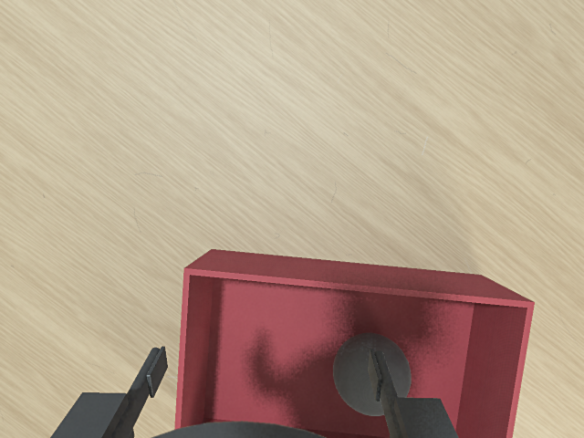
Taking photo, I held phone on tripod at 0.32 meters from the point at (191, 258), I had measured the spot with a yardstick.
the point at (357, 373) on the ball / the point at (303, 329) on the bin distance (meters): 0.07
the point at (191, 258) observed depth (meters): 0.32
